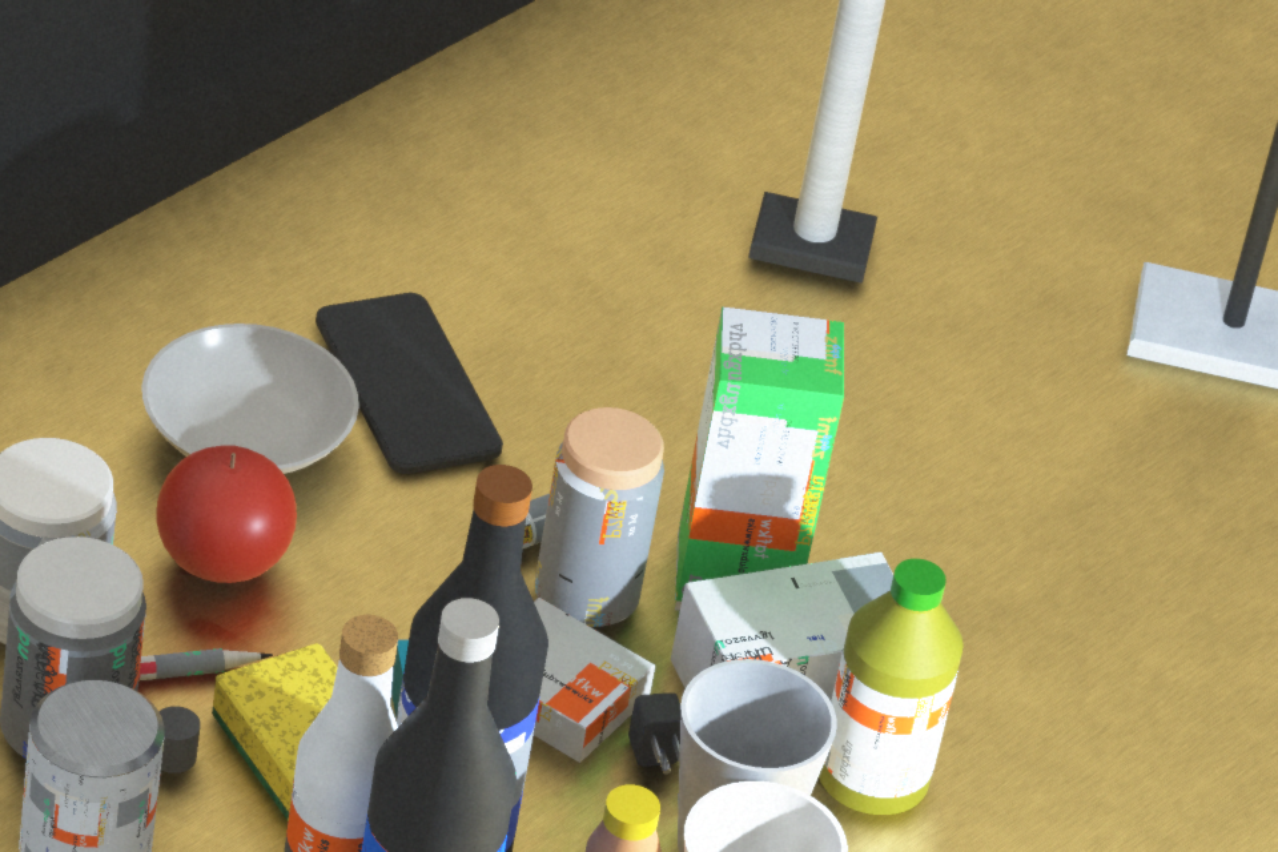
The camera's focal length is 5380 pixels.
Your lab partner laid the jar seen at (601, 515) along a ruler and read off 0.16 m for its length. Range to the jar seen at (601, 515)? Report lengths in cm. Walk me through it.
Actual size ≈ 16.0 cm, as given
Endpoints: (581, 620), (620, 408)
Size in the image = √((620 − 581)² + (620 − 408)²) = 216 px
Distance = focal length × actual size / size in the image = 5380 × 16.0 / 216 = 398.5 cm
